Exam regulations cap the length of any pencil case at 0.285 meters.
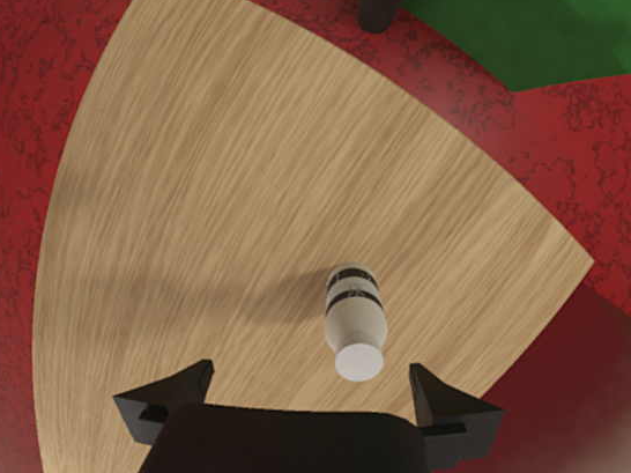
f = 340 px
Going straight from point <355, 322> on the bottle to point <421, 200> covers 0.132 meters.
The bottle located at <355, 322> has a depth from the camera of 0.216 meters.
